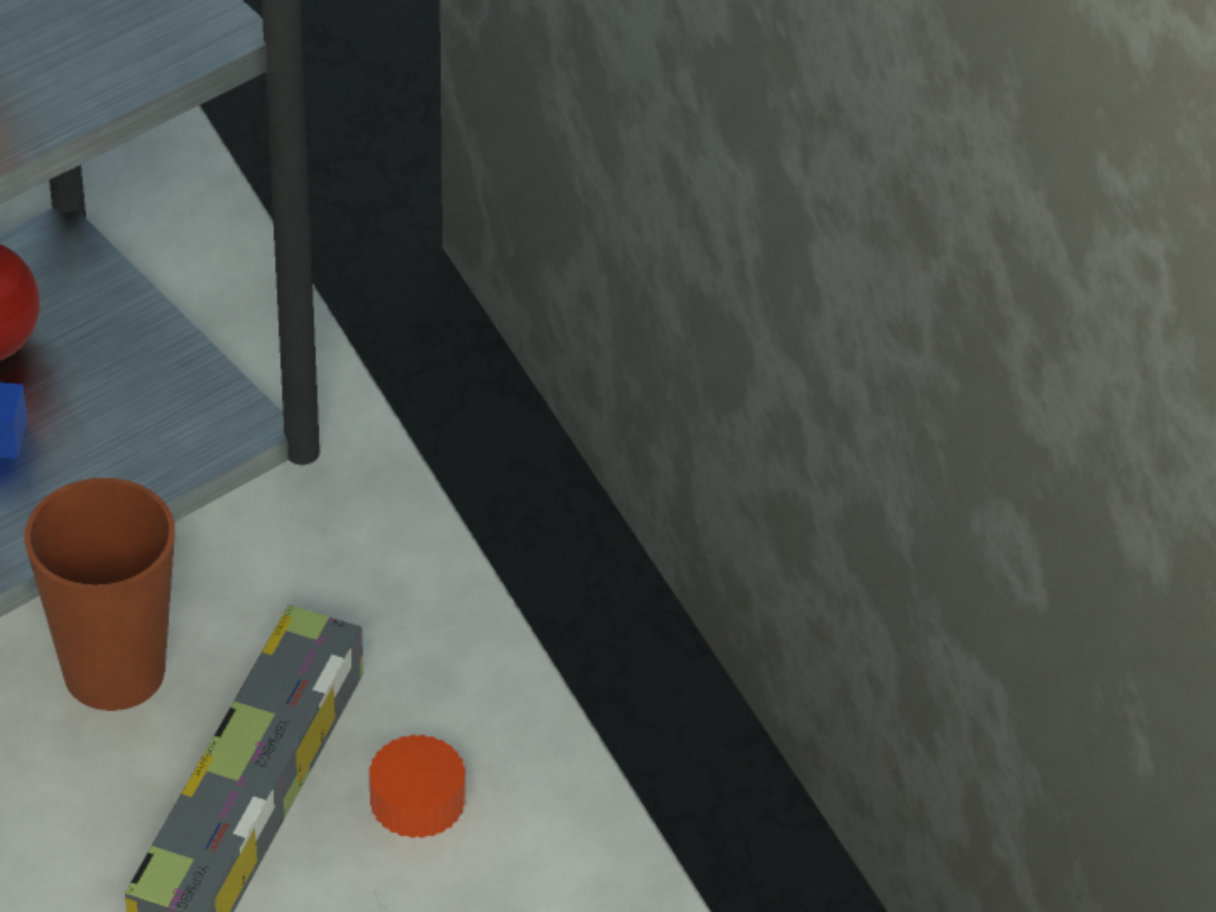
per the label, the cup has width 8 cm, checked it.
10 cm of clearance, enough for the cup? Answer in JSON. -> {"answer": true}
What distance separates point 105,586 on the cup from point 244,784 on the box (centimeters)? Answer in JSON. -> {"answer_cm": 14}
